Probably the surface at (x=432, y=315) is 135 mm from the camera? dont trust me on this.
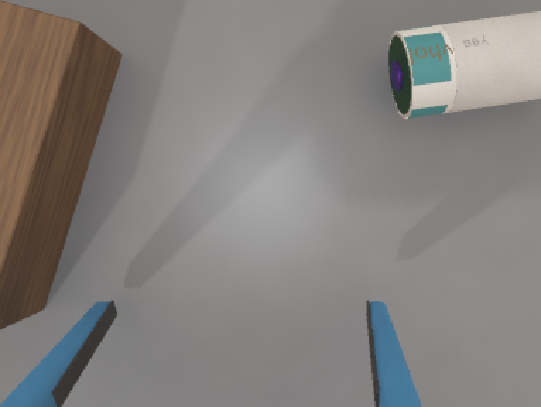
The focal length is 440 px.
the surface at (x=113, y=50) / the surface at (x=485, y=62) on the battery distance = 108 mm
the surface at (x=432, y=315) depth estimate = 139 mm
